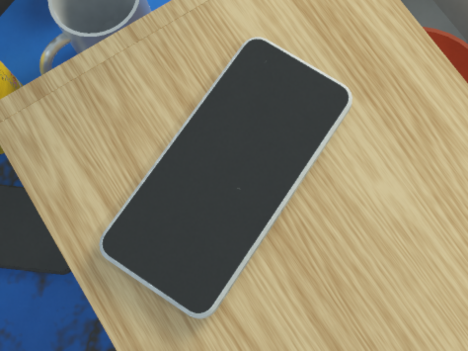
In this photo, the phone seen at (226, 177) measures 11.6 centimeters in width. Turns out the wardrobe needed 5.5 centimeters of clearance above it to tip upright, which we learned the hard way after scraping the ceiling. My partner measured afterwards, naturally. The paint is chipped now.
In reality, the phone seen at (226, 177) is 11.6 centimeters wide.
